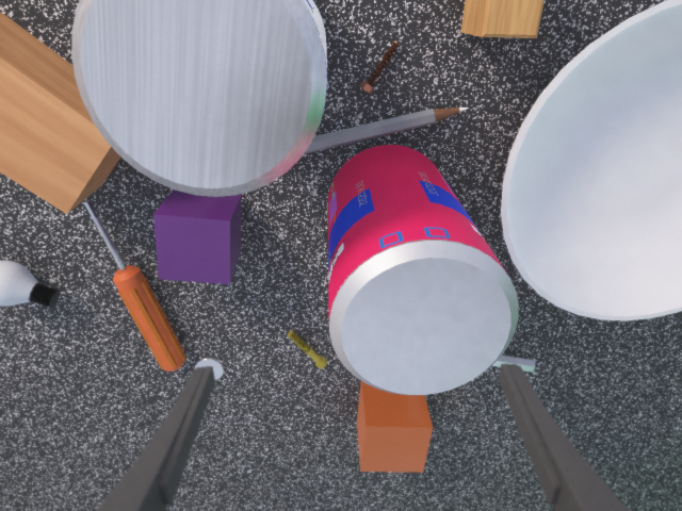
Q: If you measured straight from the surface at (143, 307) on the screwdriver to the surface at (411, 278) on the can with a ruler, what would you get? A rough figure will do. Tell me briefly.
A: Just about 7 inches.
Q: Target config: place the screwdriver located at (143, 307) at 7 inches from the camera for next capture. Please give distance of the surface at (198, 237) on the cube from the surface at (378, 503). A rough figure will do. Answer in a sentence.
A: It comes to 11 inches.
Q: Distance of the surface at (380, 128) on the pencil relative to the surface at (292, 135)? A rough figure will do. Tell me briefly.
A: Around 5 inches.
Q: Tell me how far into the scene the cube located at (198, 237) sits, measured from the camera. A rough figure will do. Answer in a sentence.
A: It's about 9 inches away.
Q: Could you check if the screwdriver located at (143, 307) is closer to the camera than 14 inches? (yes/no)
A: Yes.
